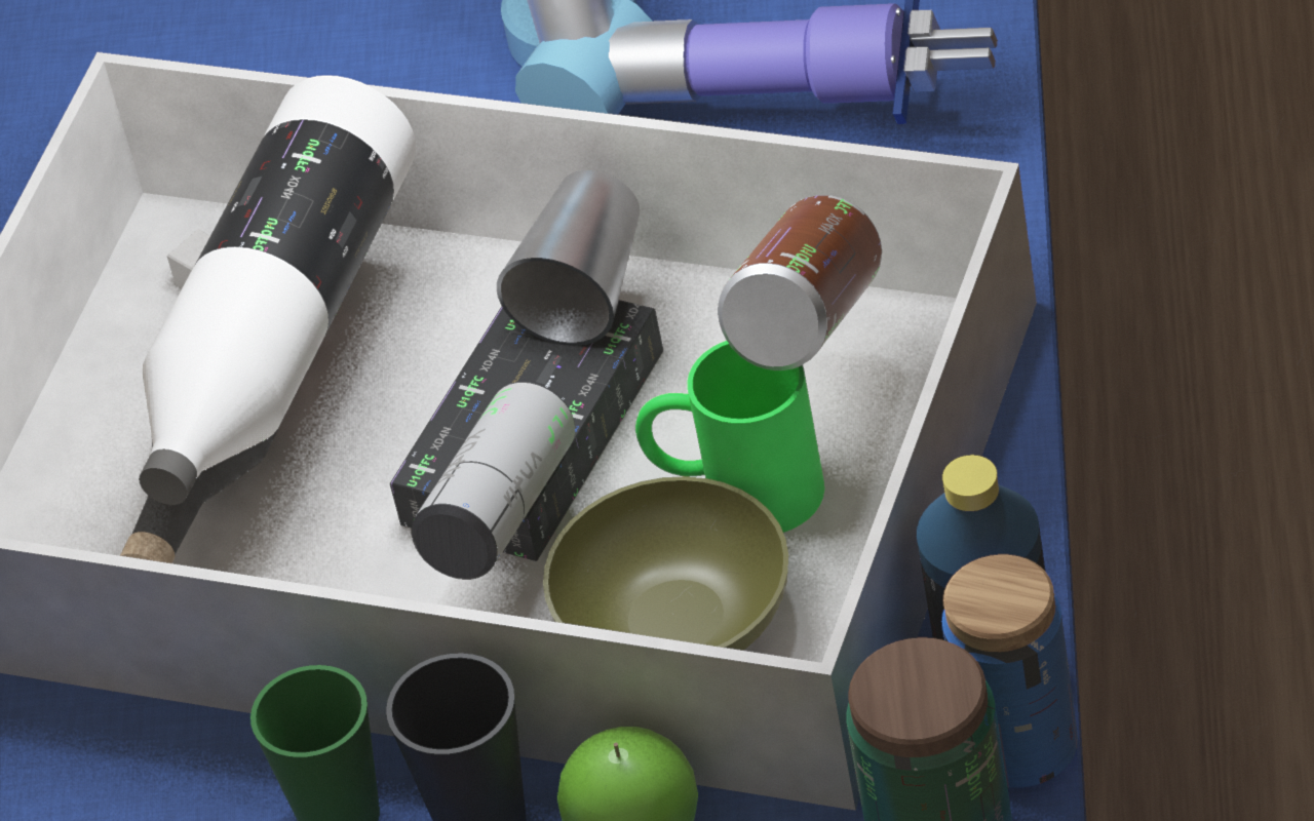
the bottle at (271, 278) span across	0.09 m
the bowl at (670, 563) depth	3.13 m
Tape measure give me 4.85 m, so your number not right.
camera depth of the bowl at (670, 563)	4.85 m
